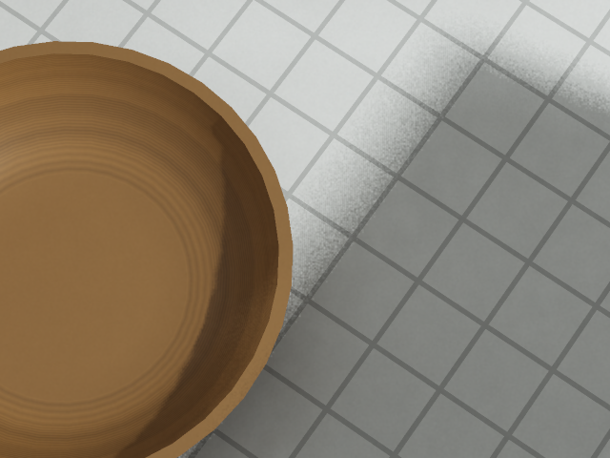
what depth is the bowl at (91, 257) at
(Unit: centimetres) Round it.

approximately 40 cm

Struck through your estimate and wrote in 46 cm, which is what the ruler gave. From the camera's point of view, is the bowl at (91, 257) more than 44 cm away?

yes

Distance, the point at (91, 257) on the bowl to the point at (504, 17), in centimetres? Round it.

approximately 13 cm

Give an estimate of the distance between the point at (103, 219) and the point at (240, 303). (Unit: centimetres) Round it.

approximately 4 cm

